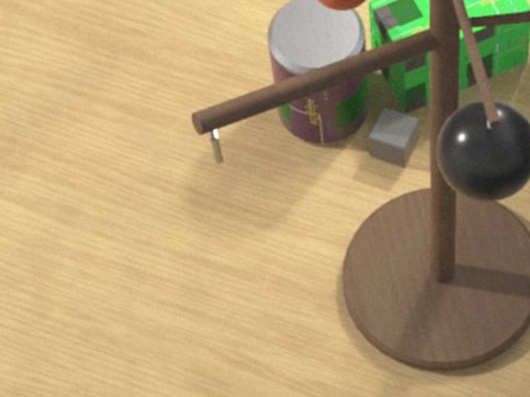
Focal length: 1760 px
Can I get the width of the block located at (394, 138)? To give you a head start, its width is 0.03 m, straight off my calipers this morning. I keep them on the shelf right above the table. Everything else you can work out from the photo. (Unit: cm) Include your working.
Real size = 3.0 cm (your figure)
So the width is 3.0 cm.
